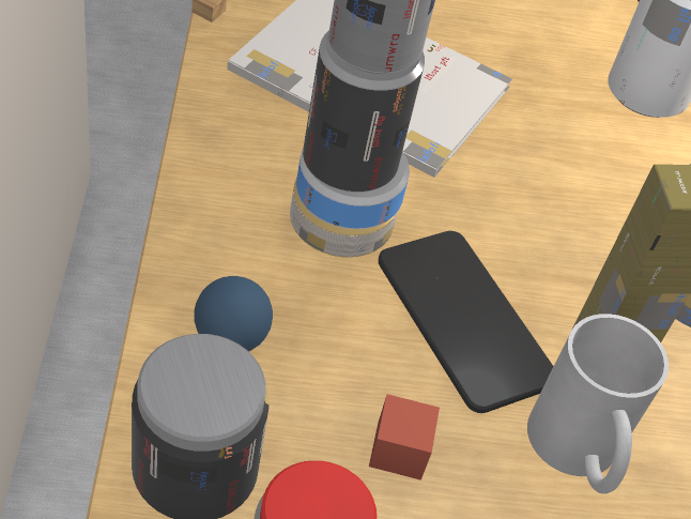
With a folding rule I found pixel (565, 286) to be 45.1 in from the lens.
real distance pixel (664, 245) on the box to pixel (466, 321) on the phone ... 8.5 in
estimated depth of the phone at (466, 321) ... 42.8 in
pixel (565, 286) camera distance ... 45.1 in
